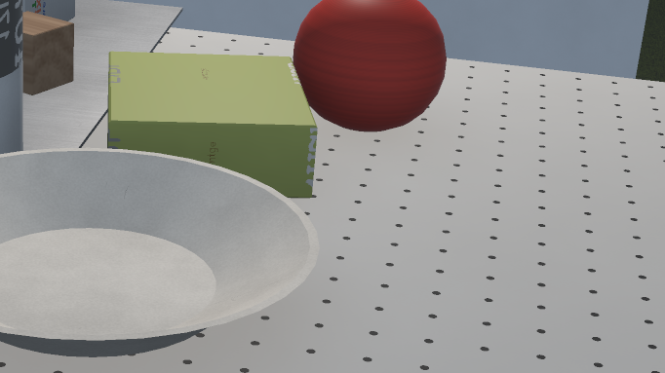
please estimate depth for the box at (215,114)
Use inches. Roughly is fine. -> 21
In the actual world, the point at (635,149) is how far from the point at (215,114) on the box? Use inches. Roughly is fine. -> 8
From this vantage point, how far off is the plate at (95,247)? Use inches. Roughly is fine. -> 19
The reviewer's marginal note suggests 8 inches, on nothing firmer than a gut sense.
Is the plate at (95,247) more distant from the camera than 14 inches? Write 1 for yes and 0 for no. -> 1
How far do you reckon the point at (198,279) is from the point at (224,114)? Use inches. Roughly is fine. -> 4
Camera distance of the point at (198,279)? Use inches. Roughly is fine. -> 18
